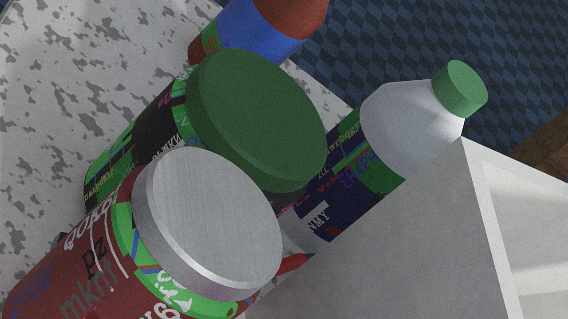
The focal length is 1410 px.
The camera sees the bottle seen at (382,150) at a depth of 77.1 cm.
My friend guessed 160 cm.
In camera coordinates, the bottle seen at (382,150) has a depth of 77.1 cm.
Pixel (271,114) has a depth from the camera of 69.1 cm.
